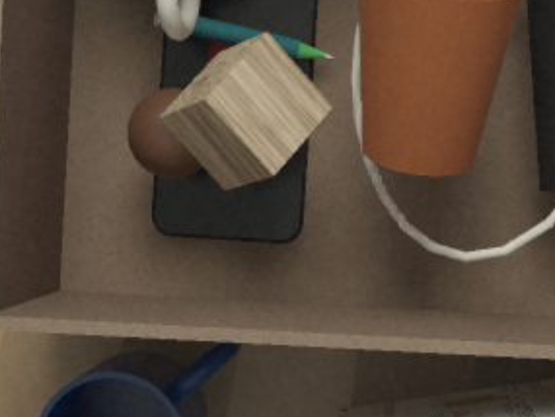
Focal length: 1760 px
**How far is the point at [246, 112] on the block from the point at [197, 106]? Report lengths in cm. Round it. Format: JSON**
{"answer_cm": 2}

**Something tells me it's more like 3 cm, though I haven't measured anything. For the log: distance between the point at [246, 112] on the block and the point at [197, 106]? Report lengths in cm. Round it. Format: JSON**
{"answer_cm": 2}

